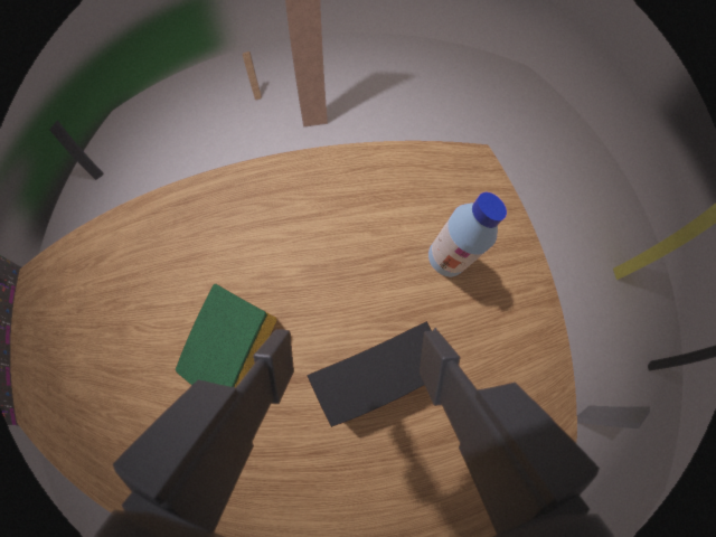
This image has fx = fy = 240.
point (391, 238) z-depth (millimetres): 293
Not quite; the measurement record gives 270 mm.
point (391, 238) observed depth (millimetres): 270
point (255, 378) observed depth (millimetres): 64
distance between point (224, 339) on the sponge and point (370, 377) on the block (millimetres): 134
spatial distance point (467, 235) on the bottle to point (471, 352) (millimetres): 129
